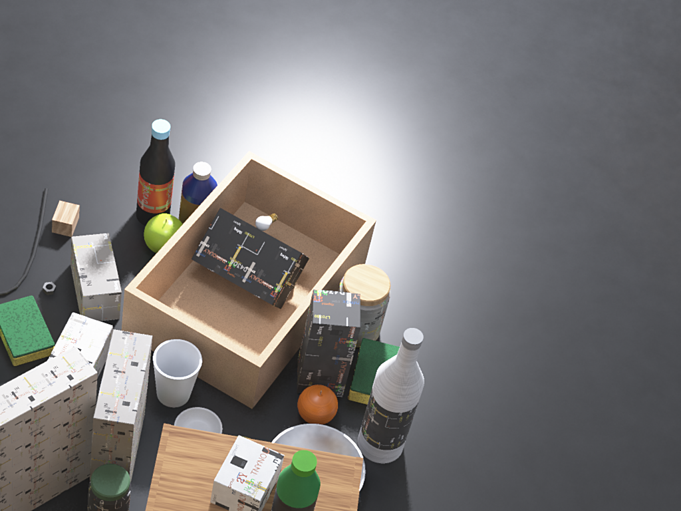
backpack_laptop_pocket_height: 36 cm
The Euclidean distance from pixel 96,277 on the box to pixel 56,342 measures 13 cm.
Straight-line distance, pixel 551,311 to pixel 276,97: 68 cm.
